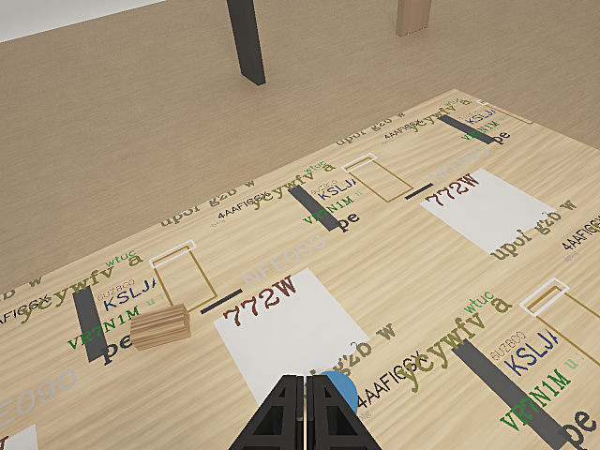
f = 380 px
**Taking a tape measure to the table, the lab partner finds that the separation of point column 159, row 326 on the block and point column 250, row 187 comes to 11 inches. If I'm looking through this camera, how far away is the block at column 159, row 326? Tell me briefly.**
16.9 inches.

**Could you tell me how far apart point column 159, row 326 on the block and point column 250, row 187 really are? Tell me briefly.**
11 inches, going by the figure you gave.

